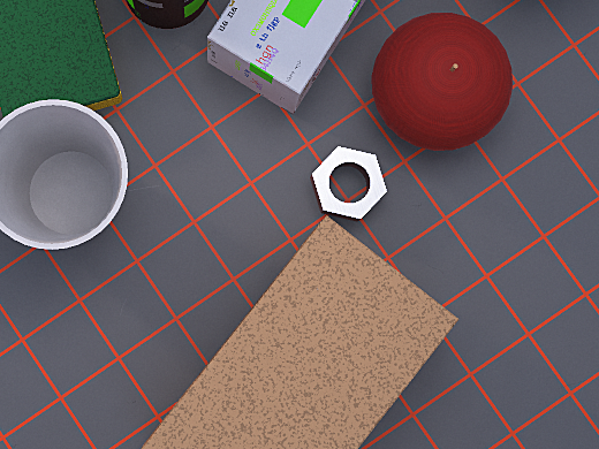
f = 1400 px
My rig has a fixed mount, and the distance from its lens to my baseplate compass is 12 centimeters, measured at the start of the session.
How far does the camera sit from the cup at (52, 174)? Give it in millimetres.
Approximately 838 mm.
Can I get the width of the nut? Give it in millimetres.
Looks like 46 mm.
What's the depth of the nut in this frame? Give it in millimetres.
Around 815 mm.
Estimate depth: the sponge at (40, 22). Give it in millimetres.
About 822 mm.
